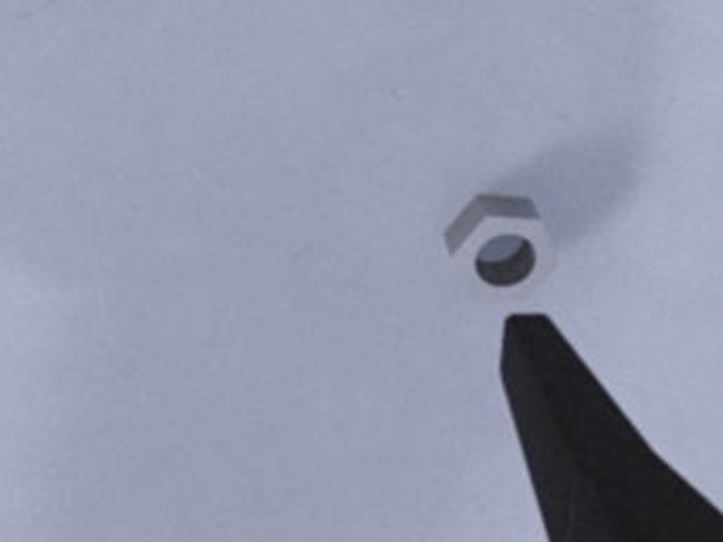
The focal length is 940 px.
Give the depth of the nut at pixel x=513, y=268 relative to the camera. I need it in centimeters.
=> Roughly 16.6 cm.
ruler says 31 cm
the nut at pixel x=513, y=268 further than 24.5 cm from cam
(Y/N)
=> Y
